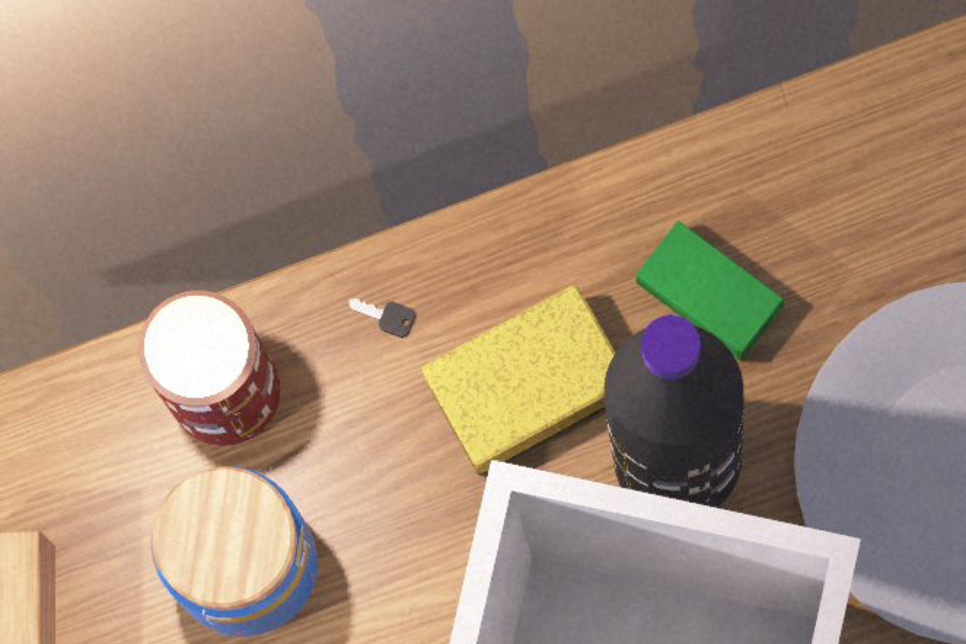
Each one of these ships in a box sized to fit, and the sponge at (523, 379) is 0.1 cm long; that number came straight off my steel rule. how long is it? 0.1 cm can't be right. It looks like about 0.1 metres.
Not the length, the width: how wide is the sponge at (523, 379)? 0.07 metres.
